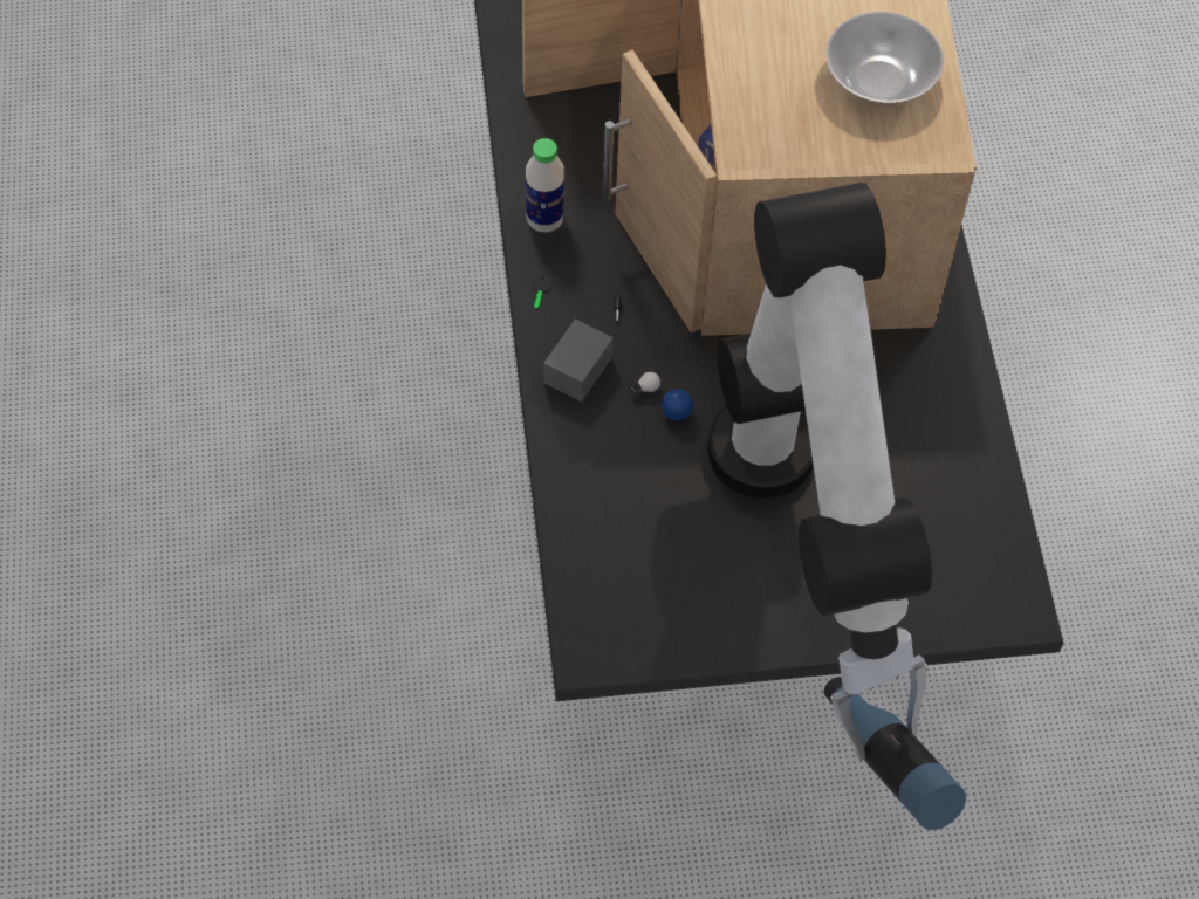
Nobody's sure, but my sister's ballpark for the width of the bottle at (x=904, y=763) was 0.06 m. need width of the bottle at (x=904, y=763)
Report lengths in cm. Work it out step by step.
Distance ~ 248.0 cm
Edge pixels: (881, 778), (919, 742)
Apparent size = sqrt((919 - 881)**2 + (778 - 742)**2) = 52 px
Focal length ~ 2280 px
Actual size = distance * apparent size / focal length = 248.0 * 52 / 2280 = 5.7 cm
